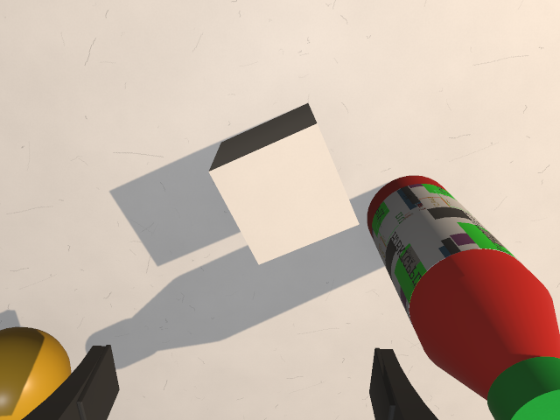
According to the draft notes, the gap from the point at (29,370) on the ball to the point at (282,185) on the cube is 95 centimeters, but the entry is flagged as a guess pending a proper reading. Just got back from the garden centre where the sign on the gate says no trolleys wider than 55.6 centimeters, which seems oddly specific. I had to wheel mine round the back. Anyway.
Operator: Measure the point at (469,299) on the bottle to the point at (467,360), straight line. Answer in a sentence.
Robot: In the real scene, the point at (469,299) on the bottle and the point at (467,360) are separated by 2.1 centimeters, point to point.
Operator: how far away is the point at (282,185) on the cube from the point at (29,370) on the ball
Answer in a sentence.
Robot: Between the point at (29,370) on the ball and the point at (282,185) on the cube, the distance is 18.7 centimeters.
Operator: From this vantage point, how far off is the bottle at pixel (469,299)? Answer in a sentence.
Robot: In camera coordinates, the bottle at pixel (469,299) has a depth of 15.9 centimeters.
